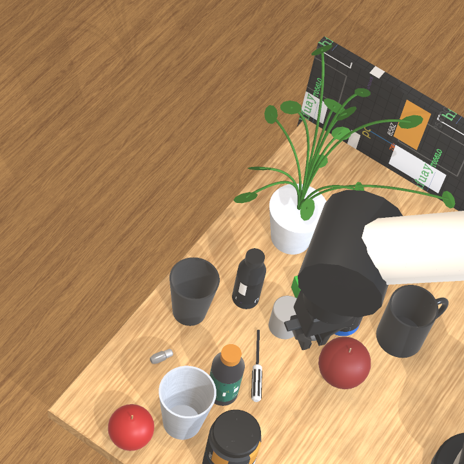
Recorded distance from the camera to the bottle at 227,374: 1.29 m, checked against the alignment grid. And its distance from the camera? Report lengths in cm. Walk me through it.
Depth ≈ 129.0 cm (from the question)
No estimate is needed, so the answer is 129.0 cm.
